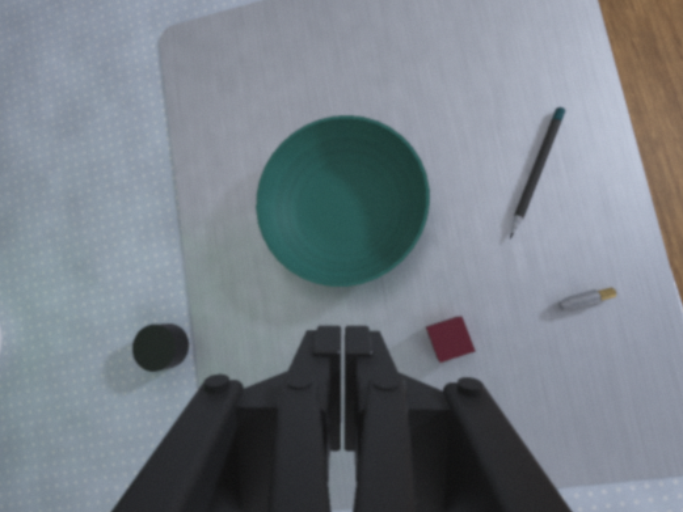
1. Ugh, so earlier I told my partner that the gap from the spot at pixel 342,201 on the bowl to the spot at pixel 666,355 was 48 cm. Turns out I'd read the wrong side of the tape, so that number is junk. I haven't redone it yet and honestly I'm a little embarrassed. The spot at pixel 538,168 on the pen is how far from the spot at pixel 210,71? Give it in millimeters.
About 330 millimetres apart.
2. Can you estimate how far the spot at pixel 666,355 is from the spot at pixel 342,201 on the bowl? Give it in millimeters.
It comes to 295 millimetres.
